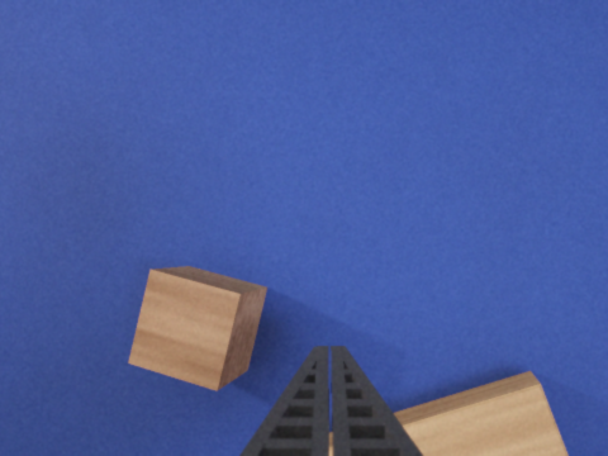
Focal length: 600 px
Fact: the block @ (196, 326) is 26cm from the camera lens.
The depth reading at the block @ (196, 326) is 26cm.
